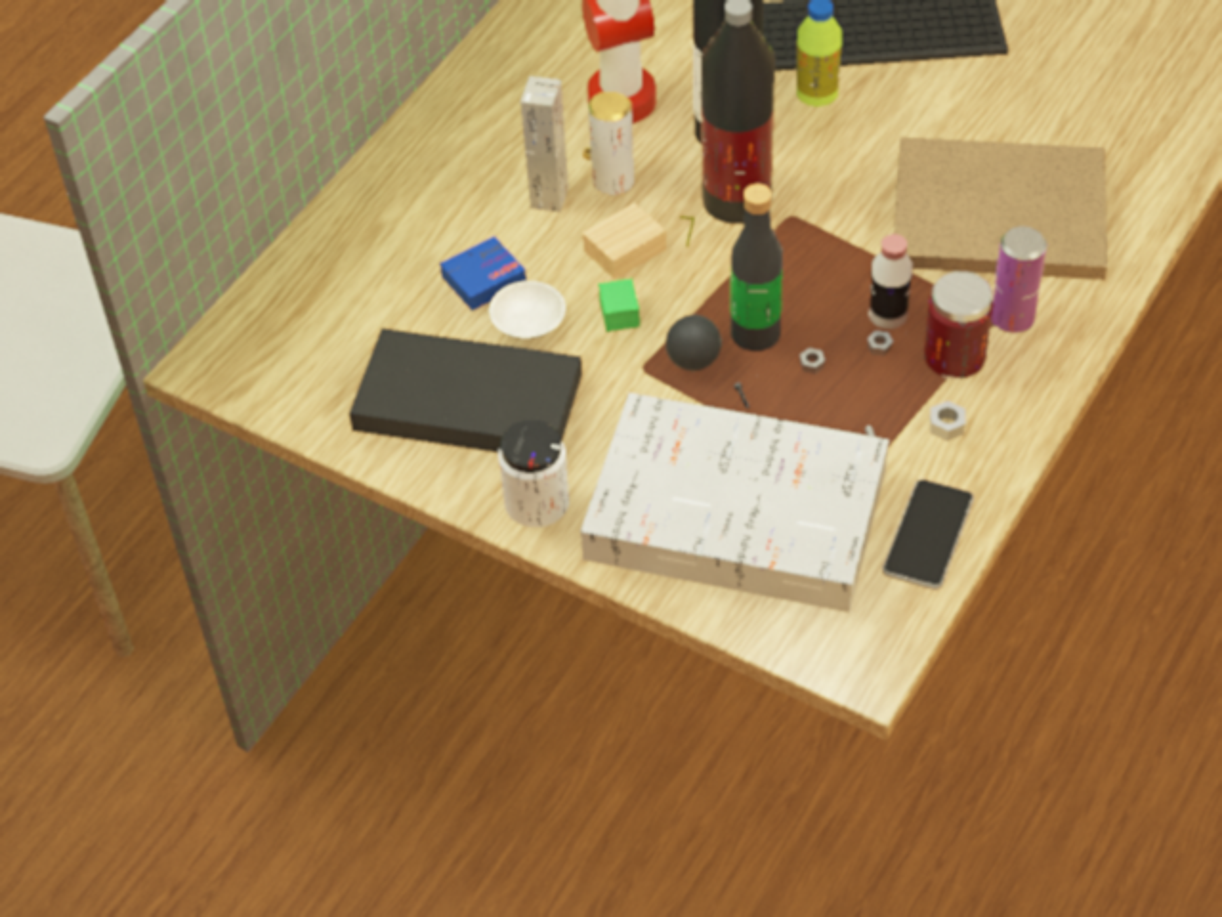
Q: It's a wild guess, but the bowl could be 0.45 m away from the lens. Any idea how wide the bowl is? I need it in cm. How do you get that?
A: Depth ≈ 276.8 cm
Endpoints: (491, 310), (564, 310)
Span in pixels = 564 − 491 = 73 px
Focal length ≈ 2300 px
Actual span = depth × span in pixels / focal length = 276.8 × 73 / 2300 = 8.8 cm
